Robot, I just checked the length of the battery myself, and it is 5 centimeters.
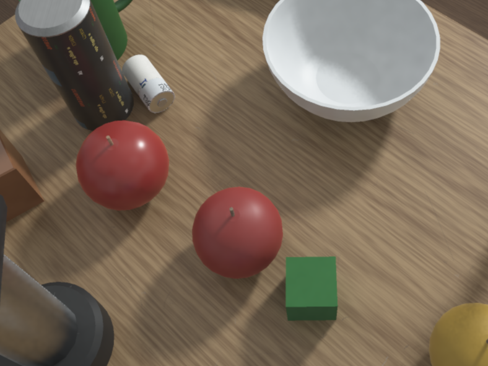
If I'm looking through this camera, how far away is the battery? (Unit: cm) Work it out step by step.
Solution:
Physical size ≈ 5.0 cm (from the question)
Edges: (129, 59), (166, 108)
Size in pixels = √((166 - 129)² + (108 - 59)²) = 61 px
Focal length ≈ 620 px
Distance from the camera = focal length × physical size / size in pixels = 620 × 5.0 / 61 = 50.8 cm
